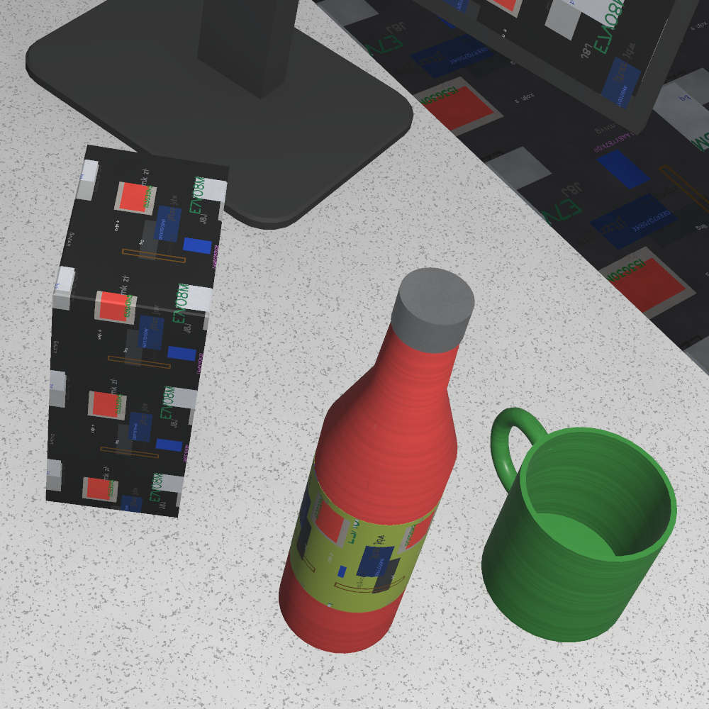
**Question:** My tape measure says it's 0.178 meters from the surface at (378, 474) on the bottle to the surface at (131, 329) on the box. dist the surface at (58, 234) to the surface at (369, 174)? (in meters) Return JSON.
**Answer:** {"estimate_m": 0.287}

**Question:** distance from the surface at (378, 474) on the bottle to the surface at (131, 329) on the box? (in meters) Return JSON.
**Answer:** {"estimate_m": 0.178}

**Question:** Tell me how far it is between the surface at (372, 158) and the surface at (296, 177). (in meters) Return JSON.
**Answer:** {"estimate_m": 0.084}

